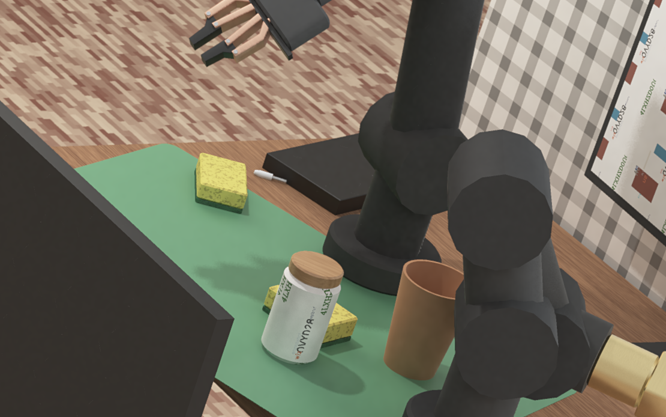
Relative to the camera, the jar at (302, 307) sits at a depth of 3.7 m.
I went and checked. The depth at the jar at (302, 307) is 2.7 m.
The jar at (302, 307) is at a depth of 2.7 m.
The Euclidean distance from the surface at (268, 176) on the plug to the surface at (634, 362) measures 0.5 m.
